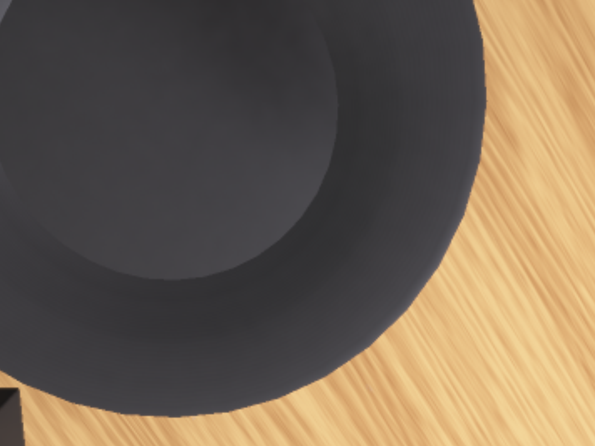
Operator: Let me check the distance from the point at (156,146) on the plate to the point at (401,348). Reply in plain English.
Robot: Around 9.4 cm.
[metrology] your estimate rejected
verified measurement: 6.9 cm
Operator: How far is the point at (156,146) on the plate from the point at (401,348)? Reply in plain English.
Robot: I'll go with the given 6.9 cm.
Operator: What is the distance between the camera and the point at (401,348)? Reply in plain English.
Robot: That's 15 cm.
